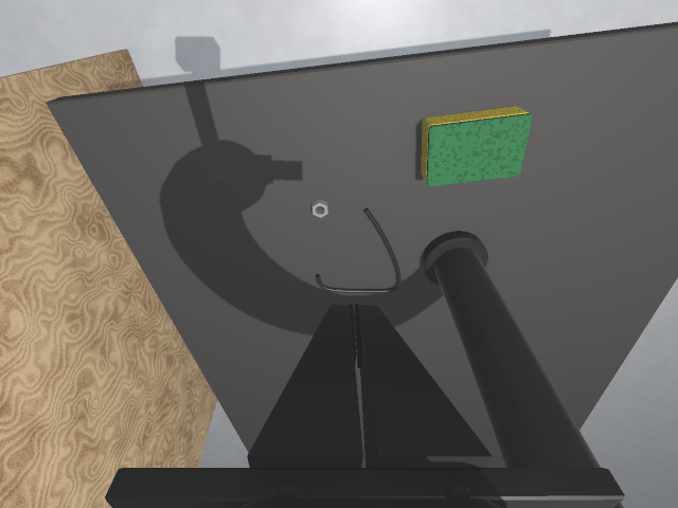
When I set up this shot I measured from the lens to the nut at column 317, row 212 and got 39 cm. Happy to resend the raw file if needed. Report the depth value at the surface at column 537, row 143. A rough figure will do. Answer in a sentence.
The depth at the surface at column 537, row 143 is 35 cm.
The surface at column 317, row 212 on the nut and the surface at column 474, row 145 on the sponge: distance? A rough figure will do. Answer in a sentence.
The 3D distance between the surface at column 317, row 212 on the nut and the surface at column 474, row 145 on the sponge comes to 18 cm.
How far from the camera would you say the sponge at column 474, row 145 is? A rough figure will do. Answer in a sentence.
The z-distance from the camera to the sponge at column 474, row 145 is 32 cm.
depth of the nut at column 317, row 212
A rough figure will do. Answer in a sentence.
Seen from the camera, the nut at column 317, row 212 lies at a depth of 39 cm.
